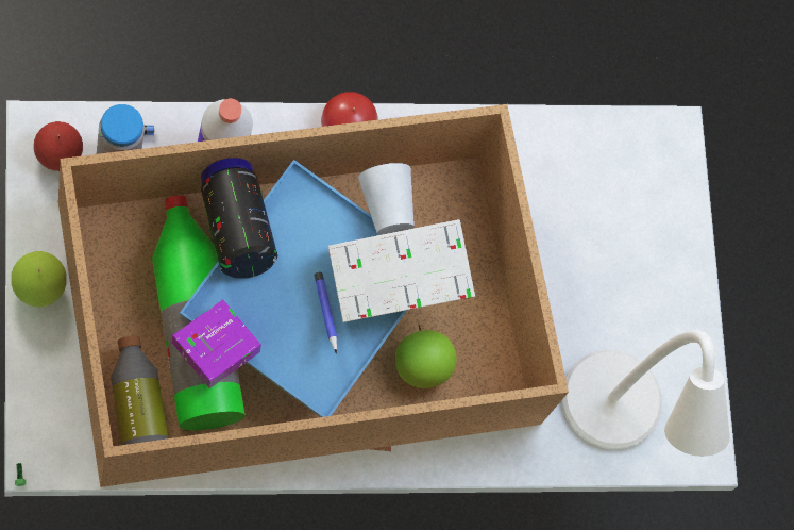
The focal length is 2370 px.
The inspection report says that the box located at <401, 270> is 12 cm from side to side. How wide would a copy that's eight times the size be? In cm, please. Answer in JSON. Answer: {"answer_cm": 96}
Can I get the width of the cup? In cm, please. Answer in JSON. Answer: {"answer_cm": 7}
